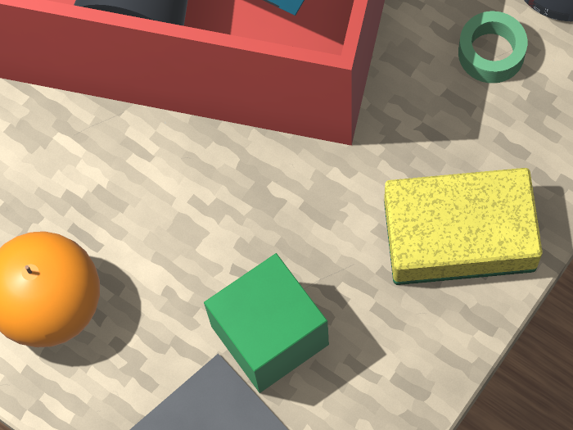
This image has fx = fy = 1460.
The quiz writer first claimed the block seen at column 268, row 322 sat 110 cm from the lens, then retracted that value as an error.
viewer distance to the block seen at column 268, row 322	94.4 cm
